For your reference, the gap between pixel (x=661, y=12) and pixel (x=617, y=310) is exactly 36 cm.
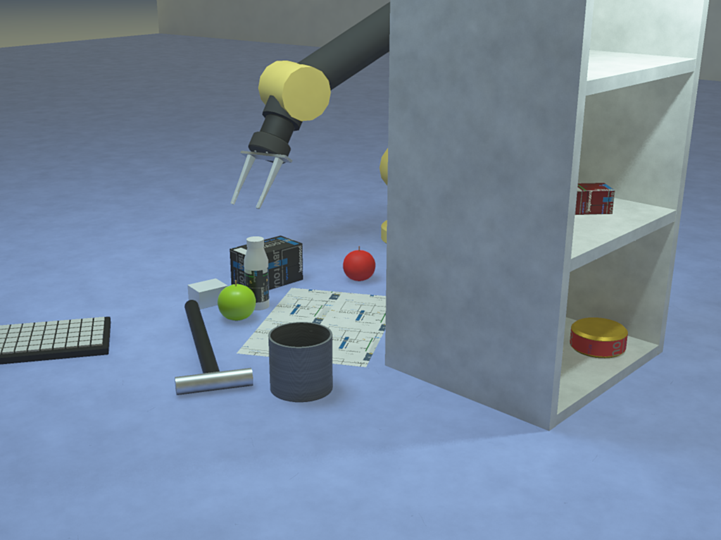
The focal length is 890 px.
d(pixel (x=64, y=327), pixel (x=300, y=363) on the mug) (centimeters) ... 36
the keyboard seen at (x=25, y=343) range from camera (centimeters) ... 109
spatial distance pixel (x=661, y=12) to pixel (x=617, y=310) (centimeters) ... 36
